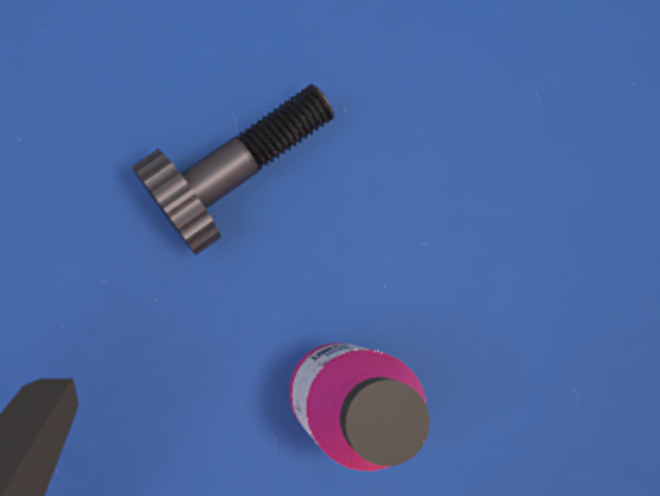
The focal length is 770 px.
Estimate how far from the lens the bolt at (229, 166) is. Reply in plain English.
Around 339 mm.
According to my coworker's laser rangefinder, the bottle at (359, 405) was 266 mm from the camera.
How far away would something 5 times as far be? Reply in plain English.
Going by the figure you gave, it's 1330 mm.
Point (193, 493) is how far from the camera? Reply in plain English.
The depth is 358 mm.
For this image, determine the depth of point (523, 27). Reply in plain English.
The depth is 403 mm.
